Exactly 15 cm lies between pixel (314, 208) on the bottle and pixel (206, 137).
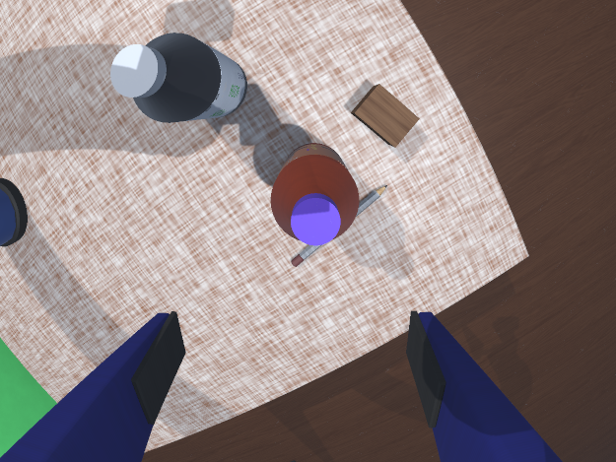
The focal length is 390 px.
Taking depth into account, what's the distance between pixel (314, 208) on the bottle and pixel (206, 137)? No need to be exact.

15 cm.

